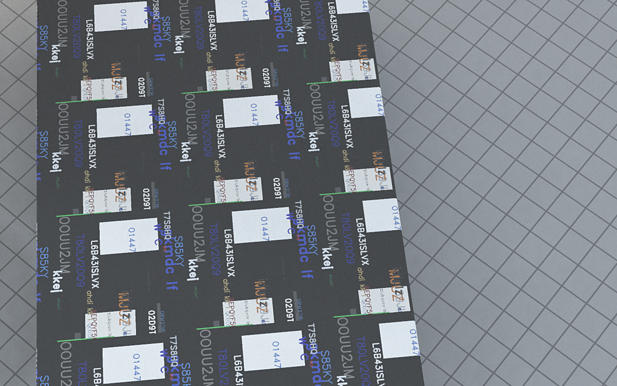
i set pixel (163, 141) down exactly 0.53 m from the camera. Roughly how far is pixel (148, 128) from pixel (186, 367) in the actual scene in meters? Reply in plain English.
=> I get 0.11 m.
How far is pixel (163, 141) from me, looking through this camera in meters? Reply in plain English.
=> The answer is 0.53 m.
